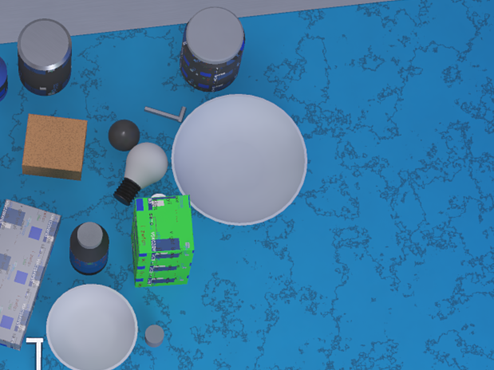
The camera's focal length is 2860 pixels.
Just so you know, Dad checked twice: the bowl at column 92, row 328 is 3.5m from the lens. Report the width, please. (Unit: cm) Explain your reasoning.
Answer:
Distance = 350.0 cm (as stated)
Endpoints: (60, 360), (123, 297)
Size in the image = √((123 - 60)² + (360 - 297)²) = 89 px
Actual size = distance · size in the image / focal length = 350.0 · 89 / 2860 = 10.9 cm
